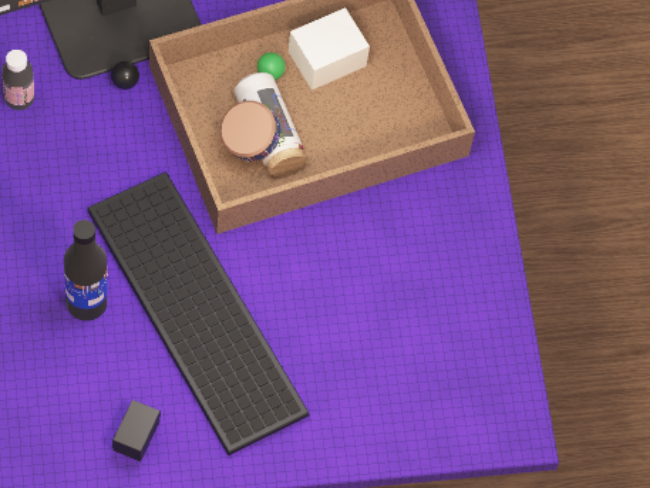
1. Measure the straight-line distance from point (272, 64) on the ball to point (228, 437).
approx 1.9 ft
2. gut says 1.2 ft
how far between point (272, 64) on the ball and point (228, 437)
It comes to 1.9 ft.
